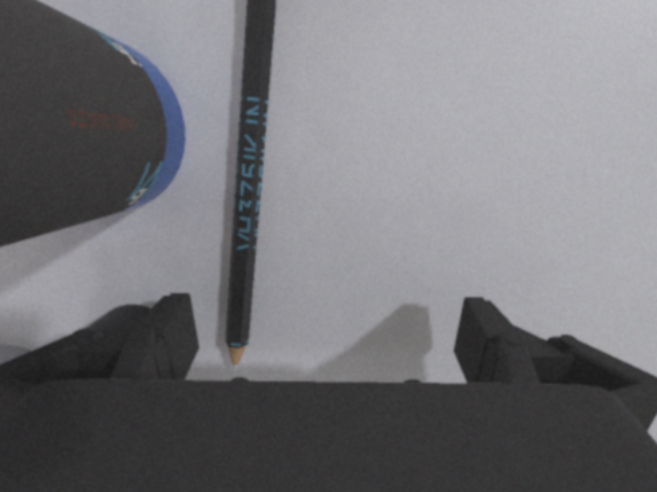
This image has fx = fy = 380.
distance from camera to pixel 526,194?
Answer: Roughly 133 millimeters.
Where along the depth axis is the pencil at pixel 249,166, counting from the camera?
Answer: Roughly 124 millimeters.
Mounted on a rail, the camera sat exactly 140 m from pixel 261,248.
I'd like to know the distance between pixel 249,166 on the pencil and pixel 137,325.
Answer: Roughly 59 millimeters.
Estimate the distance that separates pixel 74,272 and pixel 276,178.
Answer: Roughly 86 millimeters.
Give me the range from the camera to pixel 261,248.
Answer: 140 m can't be right. It looks like about 140 millimeters.
